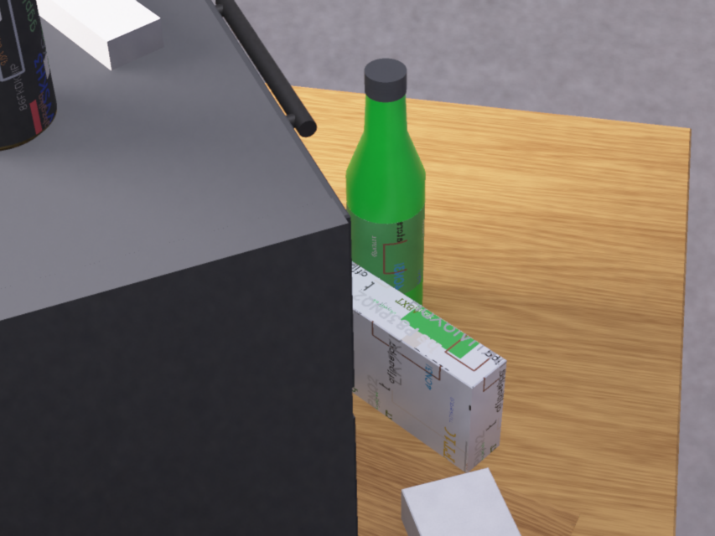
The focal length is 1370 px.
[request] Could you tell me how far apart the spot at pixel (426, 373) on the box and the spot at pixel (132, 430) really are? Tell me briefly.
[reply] About 40 cm, straight-line.
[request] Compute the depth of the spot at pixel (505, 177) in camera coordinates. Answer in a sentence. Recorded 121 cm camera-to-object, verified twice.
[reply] I'll go with the given 121 cm.
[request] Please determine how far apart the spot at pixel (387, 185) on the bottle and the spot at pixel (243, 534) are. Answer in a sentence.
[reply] I get 38 cm.
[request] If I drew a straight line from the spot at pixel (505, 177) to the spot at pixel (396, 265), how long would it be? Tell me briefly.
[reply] 23 cm
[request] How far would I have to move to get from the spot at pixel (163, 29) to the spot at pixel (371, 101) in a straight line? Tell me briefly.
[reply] Straight line: 31 cm.
